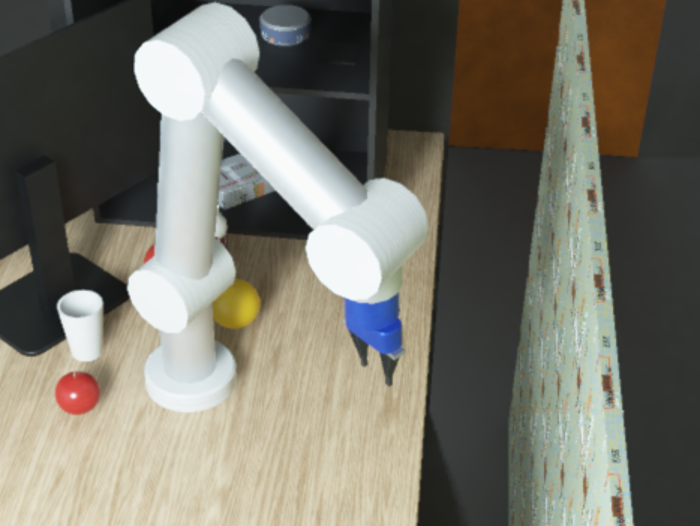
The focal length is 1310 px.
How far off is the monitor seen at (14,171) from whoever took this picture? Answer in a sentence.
The camera sees the monitor seen at (14,171) at a depth of 1.93 metres.
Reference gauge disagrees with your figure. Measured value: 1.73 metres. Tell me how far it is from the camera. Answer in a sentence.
The z-distance from the camera to the monitor seen at (14,171) is 1.73 metres.
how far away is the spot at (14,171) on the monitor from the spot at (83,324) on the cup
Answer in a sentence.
The distance from the spot at (83,324) on the cup to the spot at (14,171) on the monitor is 0.22 metres.
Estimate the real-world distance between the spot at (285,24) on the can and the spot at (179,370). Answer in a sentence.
A straight line from the spot at (285,24) on the can to the spot at (179,370) would be 0.56 metres long.
